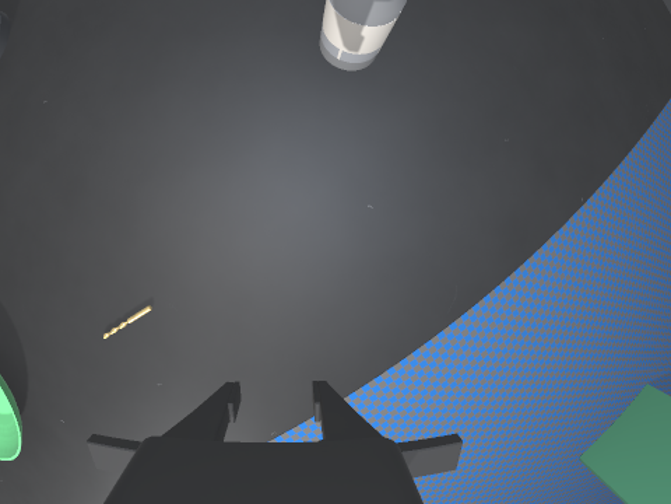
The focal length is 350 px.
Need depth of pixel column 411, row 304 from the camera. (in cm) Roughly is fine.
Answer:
It's 27 cm away.
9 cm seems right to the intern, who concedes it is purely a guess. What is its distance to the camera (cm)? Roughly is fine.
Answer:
It's about 27 cm away.
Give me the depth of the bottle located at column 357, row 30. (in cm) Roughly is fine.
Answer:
I'd say 18 cm.
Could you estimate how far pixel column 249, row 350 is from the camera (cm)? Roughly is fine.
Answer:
Maybe 26 cm.
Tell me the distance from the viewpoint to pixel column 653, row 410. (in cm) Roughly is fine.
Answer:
138 cm.
